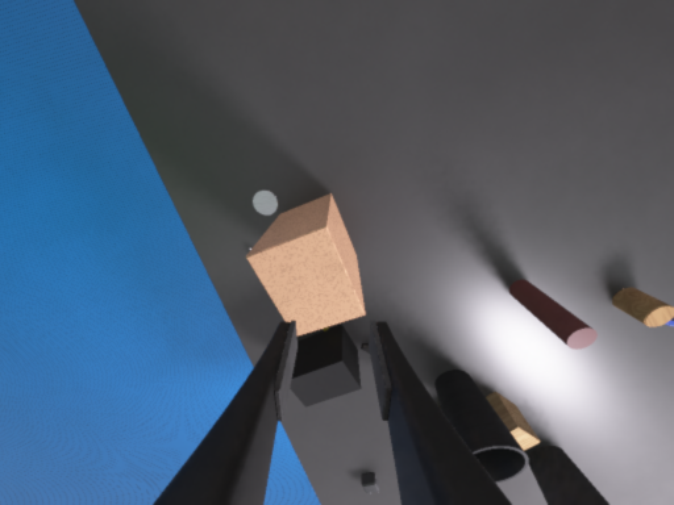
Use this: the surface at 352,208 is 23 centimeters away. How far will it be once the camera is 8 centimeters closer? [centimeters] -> 15 centimeters
